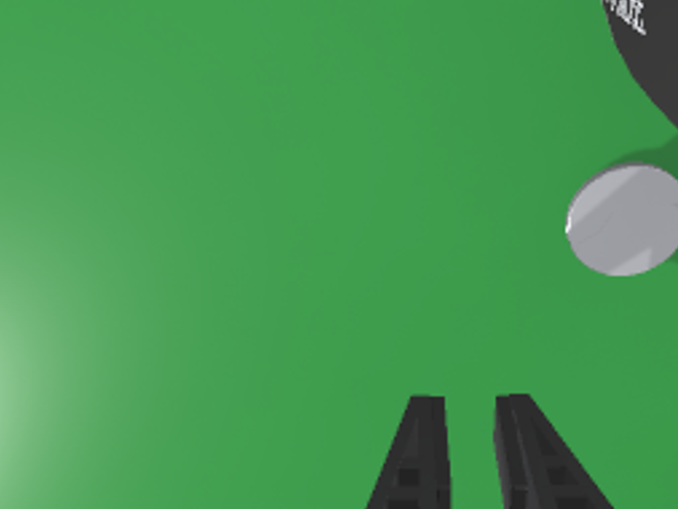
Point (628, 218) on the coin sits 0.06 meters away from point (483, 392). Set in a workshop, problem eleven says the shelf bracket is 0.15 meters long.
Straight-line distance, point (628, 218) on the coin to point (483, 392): 0.06 meters.
